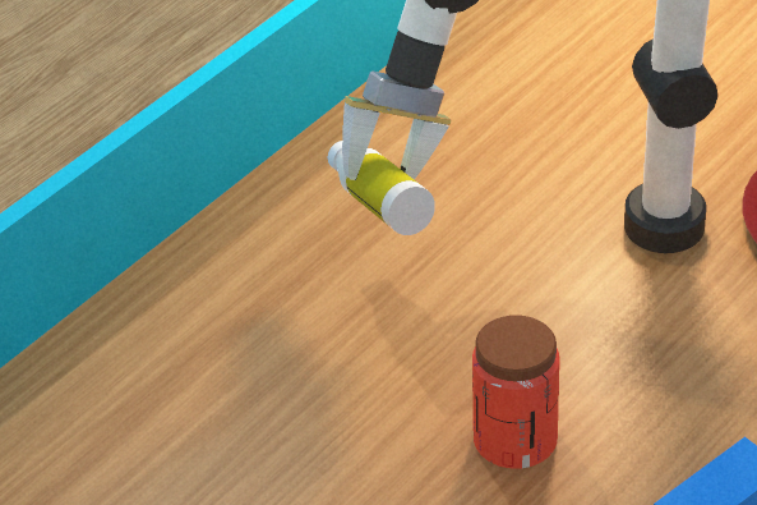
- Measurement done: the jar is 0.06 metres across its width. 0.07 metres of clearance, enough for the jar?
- yes
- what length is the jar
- 0.11 metres
